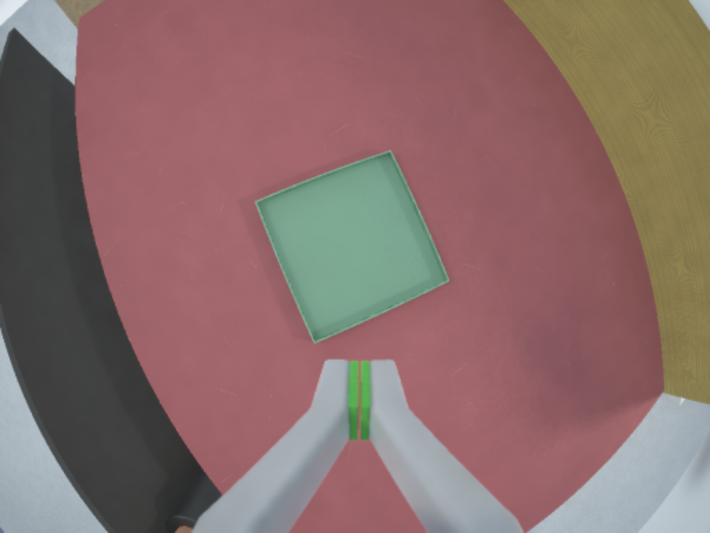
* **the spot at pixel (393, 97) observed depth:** 0.429 m
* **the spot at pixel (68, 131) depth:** 0.504 m
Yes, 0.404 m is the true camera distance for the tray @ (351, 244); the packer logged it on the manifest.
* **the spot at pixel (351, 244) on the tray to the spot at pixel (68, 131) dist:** 0.823 m
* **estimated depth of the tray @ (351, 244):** 0.404 m
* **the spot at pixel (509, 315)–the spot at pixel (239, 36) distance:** 0.647 m
